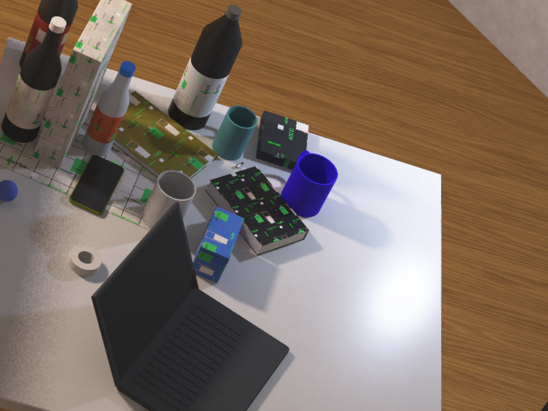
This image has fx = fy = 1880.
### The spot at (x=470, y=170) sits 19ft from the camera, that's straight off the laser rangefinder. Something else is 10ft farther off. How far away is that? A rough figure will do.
29ft

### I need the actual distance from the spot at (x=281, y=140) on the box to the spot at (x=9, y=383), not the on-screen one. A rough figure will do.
~3ft

